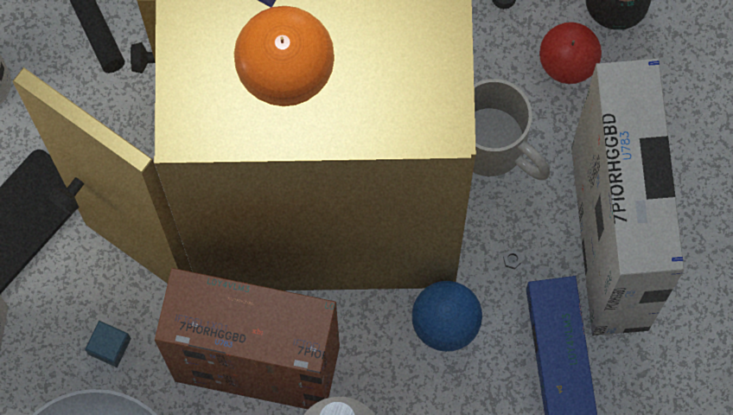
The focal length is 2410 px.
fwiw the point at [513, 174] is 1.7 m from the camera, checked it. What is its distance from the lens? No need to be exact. 1.7 m
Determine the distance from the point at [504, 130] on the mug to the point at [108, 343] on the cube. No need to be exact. 0.3 m
